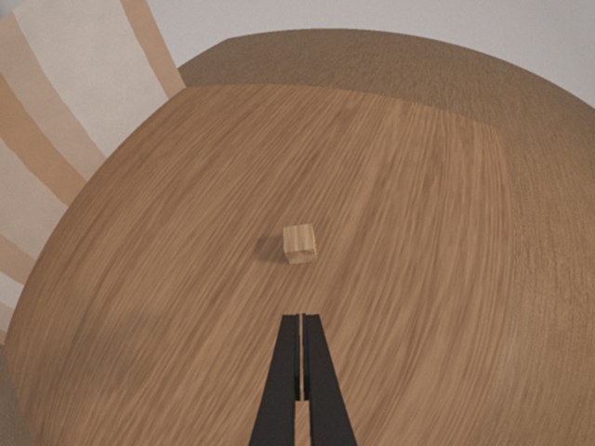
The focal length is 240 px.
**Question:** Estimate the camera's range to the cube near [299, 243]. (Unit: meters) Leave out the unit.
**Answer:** 0.252

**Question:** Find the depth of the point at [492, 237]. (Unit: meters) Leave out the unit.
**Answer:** 0.24

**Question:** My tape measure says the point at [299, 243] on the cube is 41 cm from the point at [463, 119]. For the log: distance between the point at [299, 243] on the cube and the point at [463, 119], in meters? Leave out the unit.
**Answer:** 0.41

